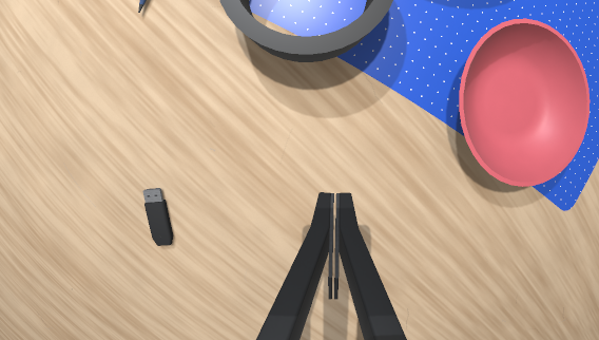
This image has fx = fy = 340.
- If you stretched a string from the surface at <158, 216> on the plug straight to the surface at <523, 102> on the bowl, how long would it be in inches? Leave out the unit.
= 10.8
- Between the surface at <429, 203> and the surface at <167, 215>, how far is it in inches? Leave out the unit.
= 7.4
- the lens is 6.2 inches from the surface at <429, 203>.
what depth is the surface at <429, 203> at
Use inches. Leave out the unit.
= 6.2
